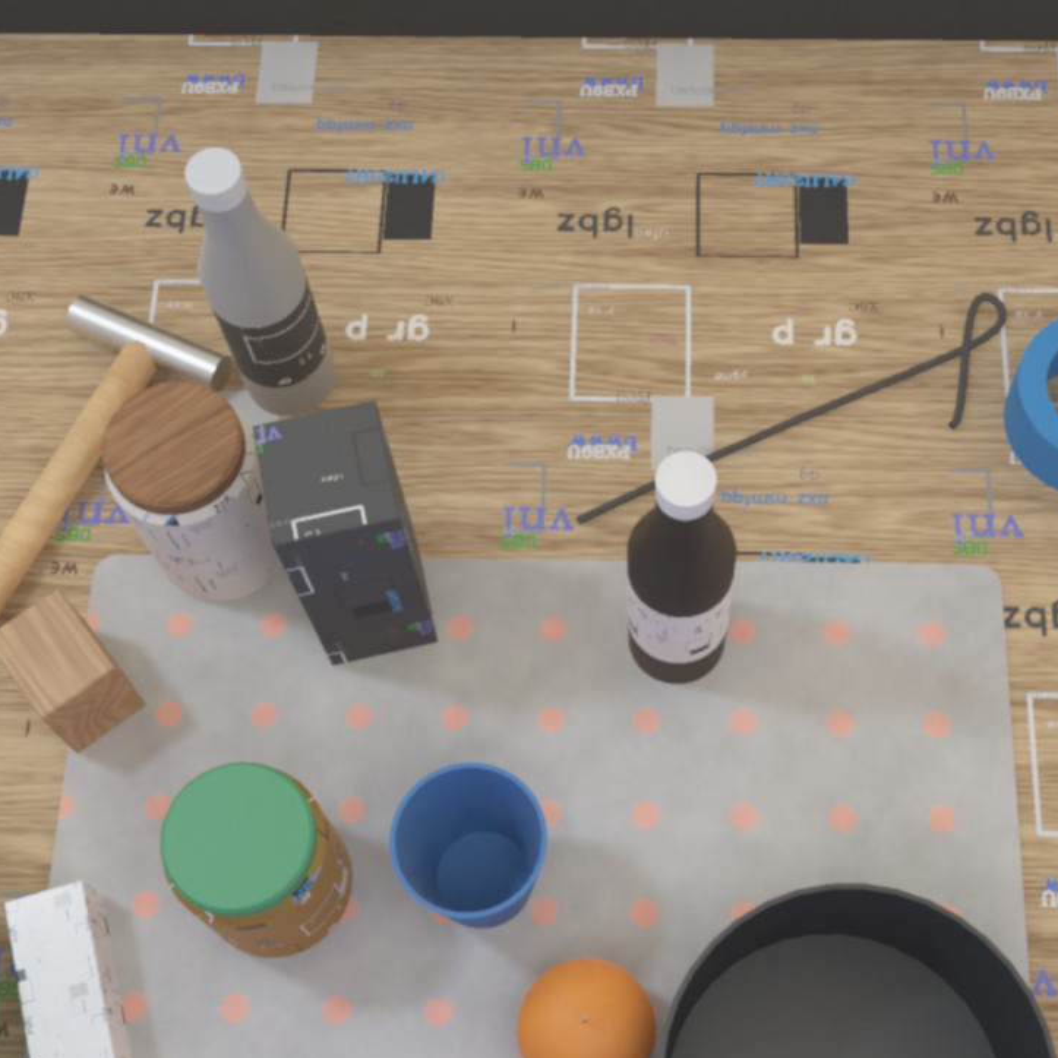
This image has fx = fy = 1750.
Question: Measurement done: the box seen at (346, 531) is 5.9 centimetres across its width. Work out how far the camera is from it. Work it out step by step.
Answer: Real size ≈ 5.9 cm (from the question)
Endpoints: (275, 549), (411, 519)
Size in pixels = √((411 - 275)² + (549 - 519)²) = 139 px
Depth = focal length × real size / size in pixels = 1750 × 5.9 / 139 = 74.3 cm
